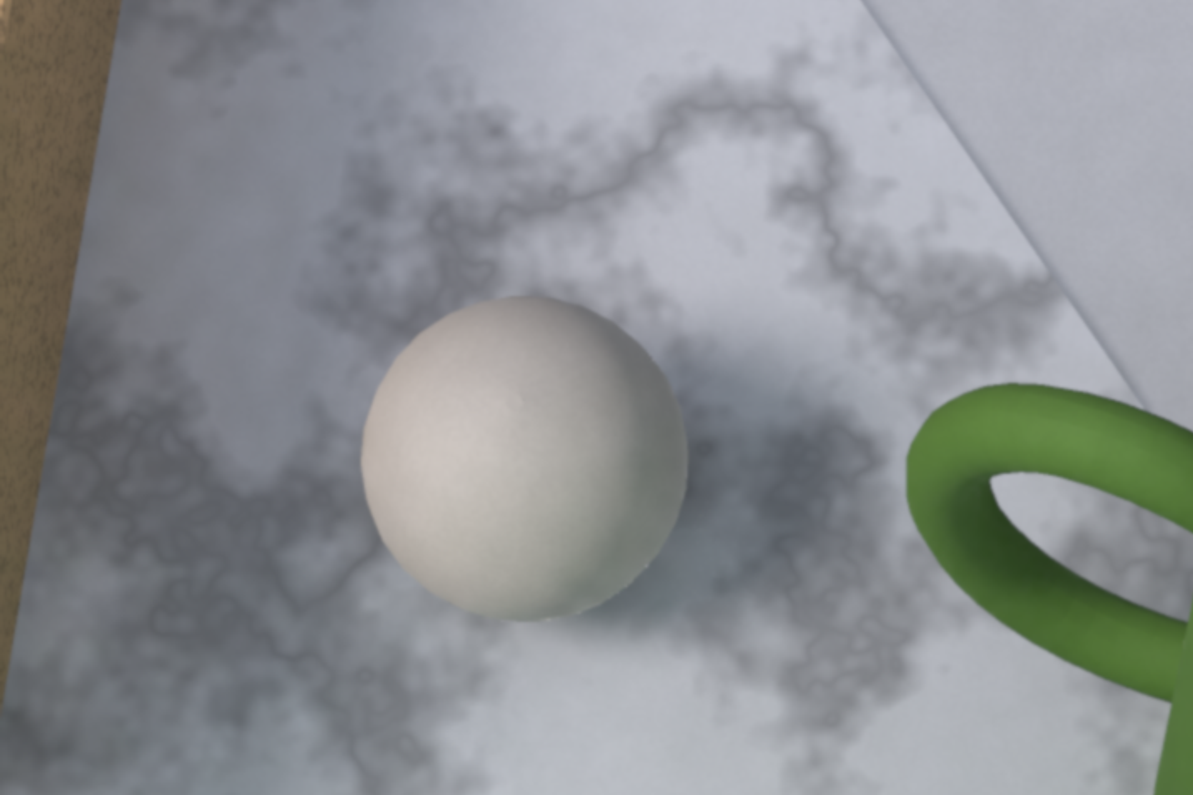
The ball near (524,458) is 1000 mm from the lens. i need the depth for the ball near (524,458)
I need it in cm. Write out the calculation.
Distance ≈ 100.0 cm (from the question)
There's nothing to calculate: the depth is 100.0 cm.
